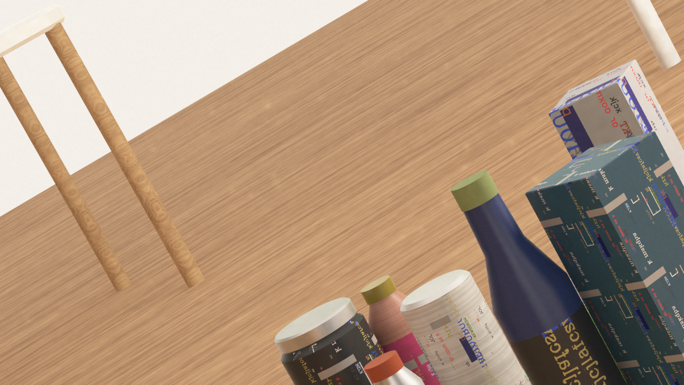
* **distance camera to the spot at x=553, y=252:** 246 cm
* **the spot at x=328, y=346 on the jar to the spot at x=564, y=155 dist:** 96 cm
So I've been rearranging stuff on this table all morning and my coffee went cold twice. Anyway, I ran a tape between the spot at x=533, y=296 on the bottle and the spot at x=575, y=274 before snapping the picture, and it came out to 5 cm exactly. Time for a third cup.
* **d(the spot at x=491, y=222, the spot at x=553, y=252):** 84 cm
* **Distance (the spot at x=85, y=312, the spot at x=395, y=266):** 116 cm
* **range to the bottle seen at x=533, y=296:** 176 cm
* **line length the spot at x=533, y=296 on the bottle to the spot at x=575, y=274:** 5 cm
